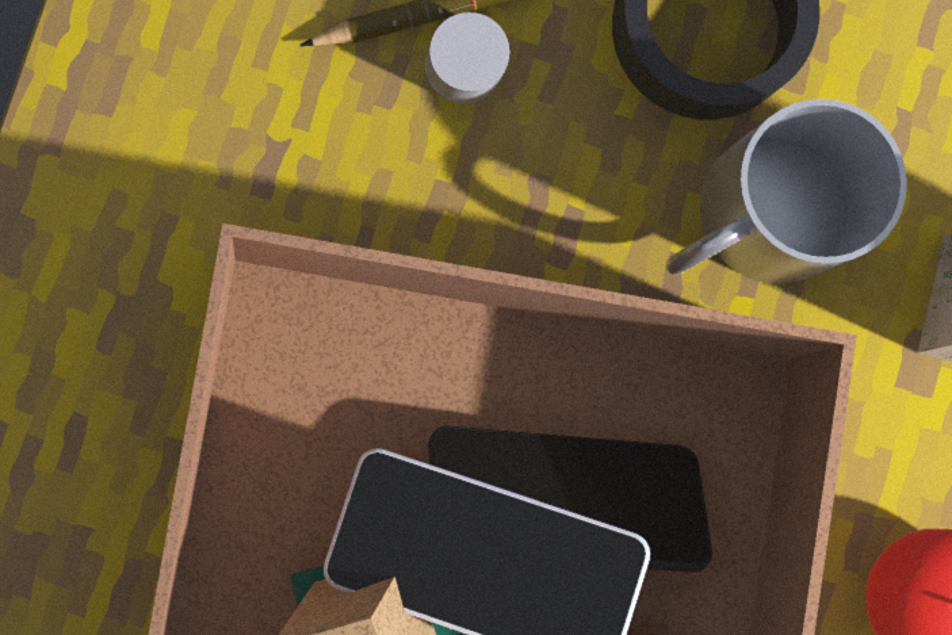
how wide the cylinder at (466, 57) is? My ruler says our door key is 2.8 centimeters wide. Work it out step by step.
Distance from the camera ≈ 124.7 cm
Endpoints: (432, 40), (501, 75)
Size in pixels = √((501 - 432)² + (75 - 40)²) = 77 px
Focal length ≈ 2460 px
Physical size = distance from the camera × size in pixels / focal length = 124.7 × 77 / 2460 = 3.9 cm
